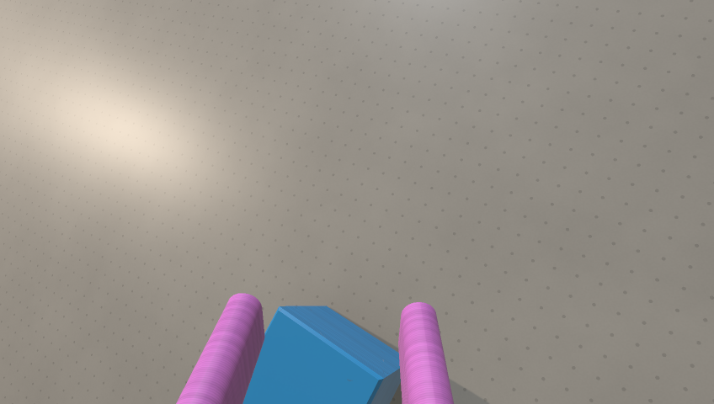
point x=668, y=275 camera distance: 17.9 centimetres.
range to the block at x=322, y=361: 16.6 centimetres.
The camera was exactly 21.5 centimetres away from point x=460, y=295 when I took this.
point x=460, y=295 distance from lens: 21.5 centimetres.
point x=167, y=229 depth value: 29.3 centimetres.
